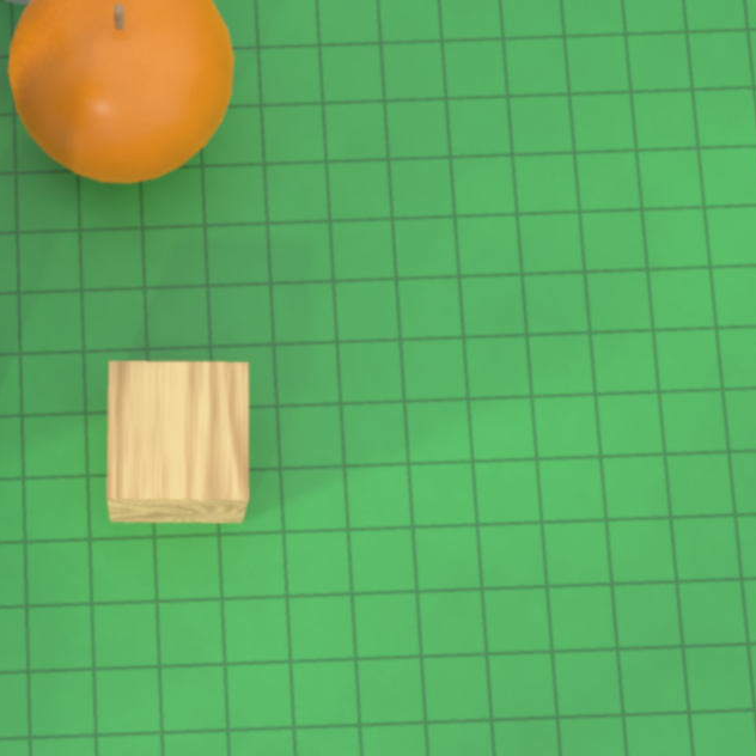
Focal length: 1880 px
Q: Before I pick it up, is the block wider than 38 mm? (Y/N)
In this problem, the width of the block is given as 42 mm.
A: Y.
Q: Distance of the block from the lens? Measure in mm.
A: Approx. 566 mm.
